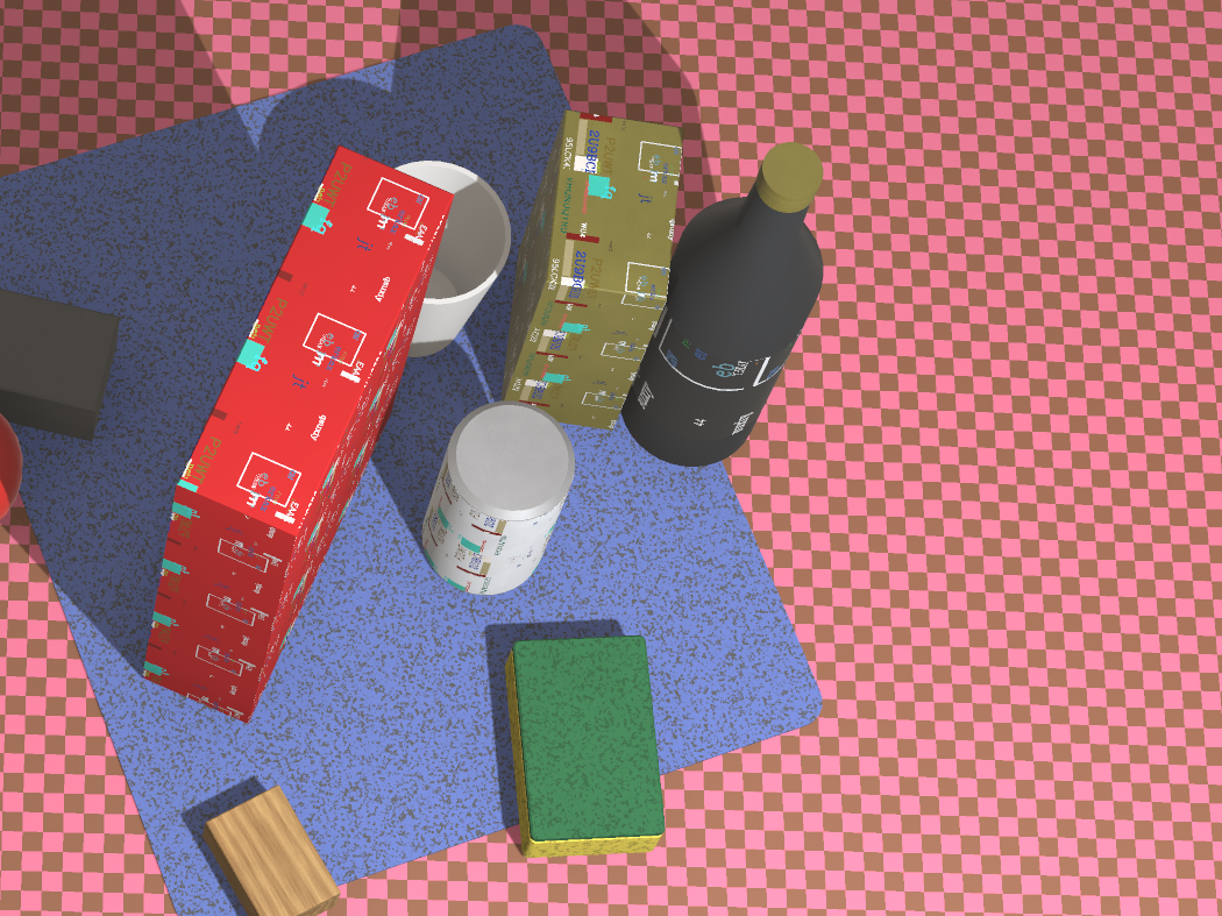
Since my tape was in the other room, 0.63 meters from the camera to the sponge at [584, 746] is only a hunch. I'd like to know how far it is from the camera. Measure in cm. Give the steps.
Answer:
Physical size ≈ 7.5 cm
Opposite edges: (513, 752), (655, 739)
Size in pixels = √((655 - 513)² + (752 - 739)²) = 143 px
Focal length ≈ 4510 px
Distance from the camera = focal length × physical size / size in pixels = 4510 × 7.5 / 143 = 236.5 cm
